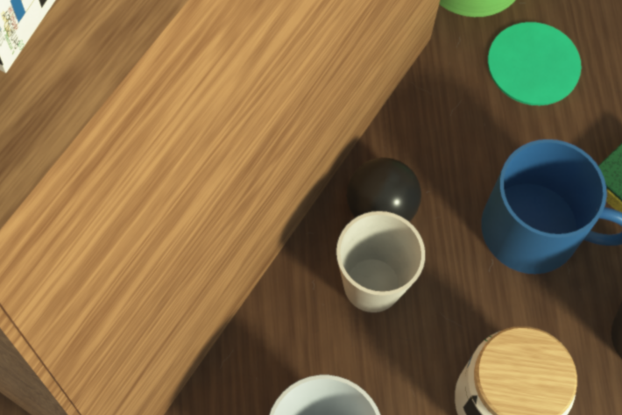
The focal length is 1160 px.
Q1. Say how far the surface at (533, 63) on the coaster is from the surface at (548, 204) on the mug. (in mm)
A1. 147mm

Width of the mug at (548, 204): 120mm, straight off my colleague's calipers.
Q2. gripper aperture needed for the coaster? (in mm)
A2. 93mm

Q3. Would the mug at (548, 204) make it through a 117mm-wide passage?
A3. nope

